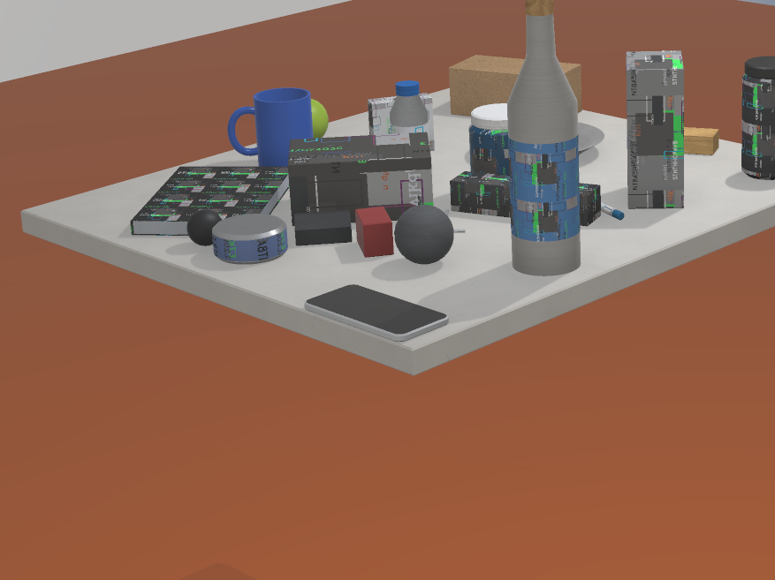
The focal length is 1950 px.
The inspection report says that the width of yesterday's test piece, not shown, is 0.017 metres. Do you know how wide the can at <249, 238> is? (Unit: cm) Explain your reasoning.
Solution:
Depth ≈ 220.6 cm
Edges: (213, 242), (286, 235)
Size in the image = √((286 - 213)² + (242 - 235)²) = 73 px
Actual size = depth × size in the image / focal length = 220.6 × 73 / 1950 = 8.3 cm
